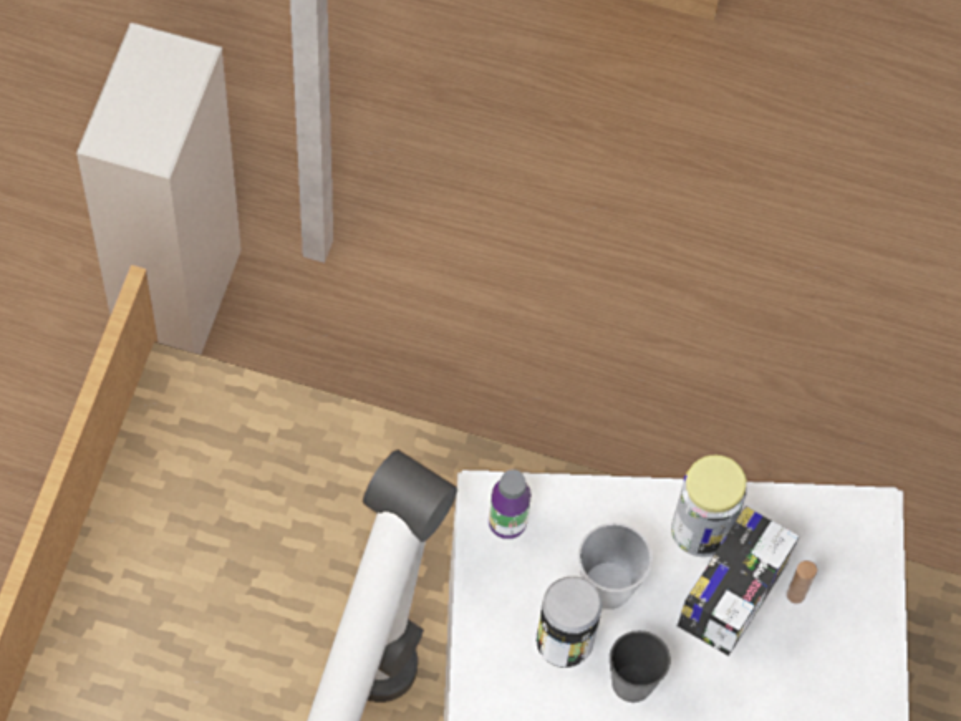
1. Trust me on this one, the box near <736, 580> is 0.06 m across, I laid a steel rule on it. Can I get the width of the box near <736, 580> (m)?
The box near <736, 580> measures 0.06 m across.
